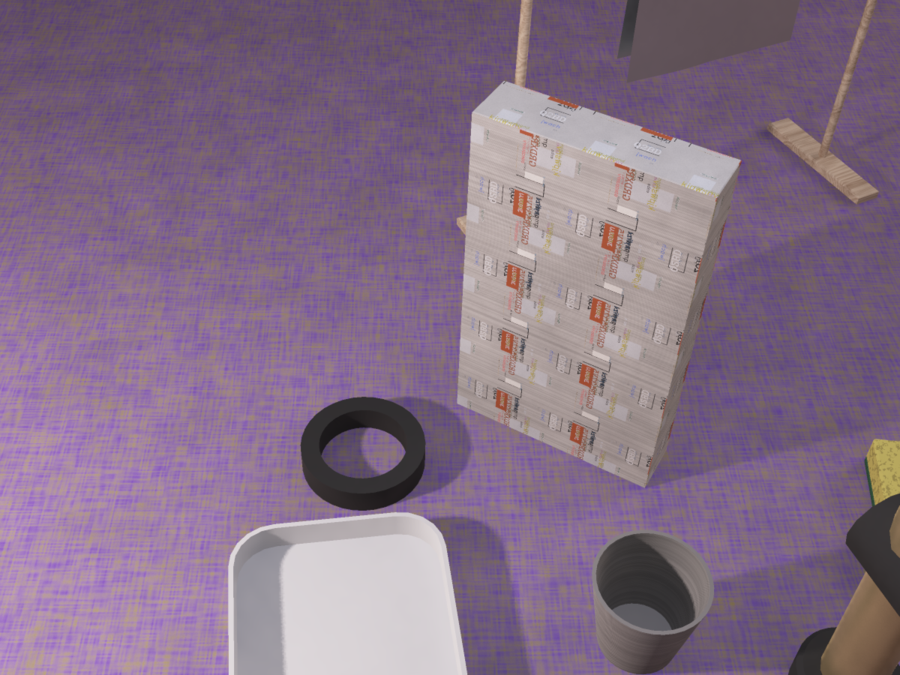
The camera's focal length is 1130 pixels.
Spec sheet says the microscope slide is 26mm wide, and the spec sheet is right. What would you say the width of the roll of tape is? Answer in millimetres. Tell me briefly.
The width of the roll of tape is 106mm.
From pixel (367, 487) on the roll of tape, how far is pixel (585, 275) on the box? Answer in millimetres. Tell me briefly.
Pixel (367, 487) on the roll of tape and pixel (585, 275) on the box are 257mm apart.
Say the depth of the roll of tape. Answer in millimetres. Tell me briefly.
In camera coordinates, the roll of tape has a depth of 944mm.
